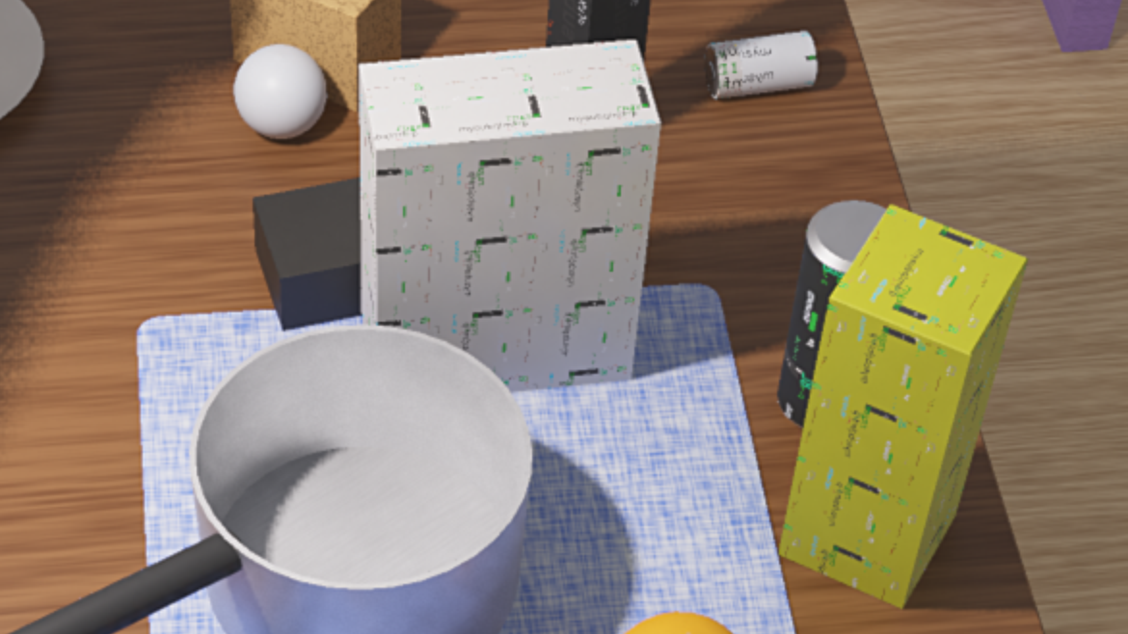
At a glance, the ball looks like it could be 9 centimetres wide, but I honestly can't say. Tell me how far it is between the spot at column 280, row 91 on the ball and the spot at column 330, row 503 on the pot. 28 centimetres.
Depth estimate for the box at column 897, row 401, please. 124 centimetres.
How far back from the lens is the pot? 138 centimetres.
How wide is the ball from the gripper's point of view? 5 centimetres.
